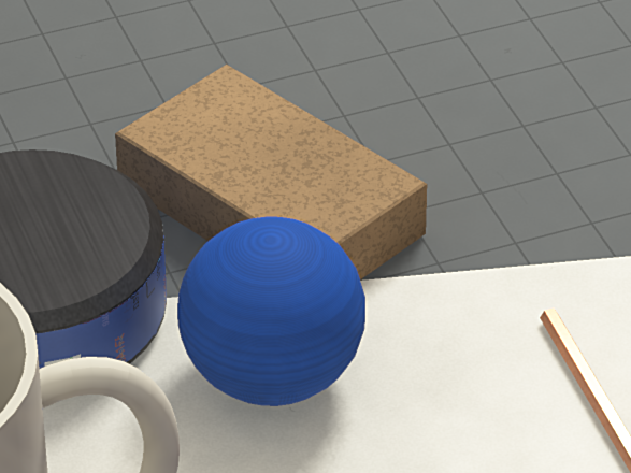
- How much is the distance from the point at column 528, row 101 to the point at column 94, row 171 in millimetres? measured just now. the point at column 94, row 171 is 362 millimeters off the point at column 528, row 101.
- 362 millimeters
